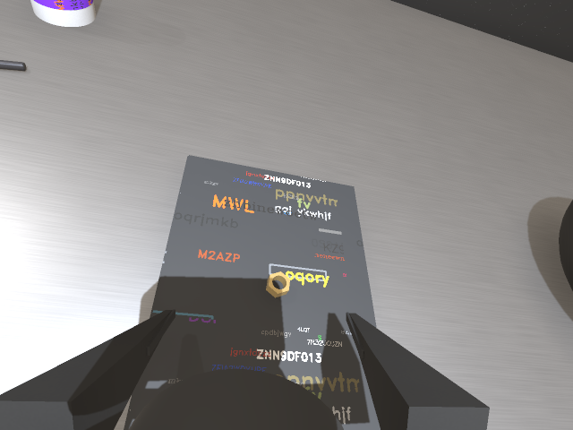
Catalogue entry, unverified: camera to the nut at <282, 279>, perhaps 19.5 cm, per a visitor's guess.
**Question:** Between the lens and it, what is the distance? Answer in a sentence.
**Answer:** I'd say 20.9 cm.

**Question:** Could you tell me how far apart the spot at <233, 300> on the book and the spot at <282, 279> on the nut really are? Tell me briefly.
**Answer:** 3.3 cm or so.

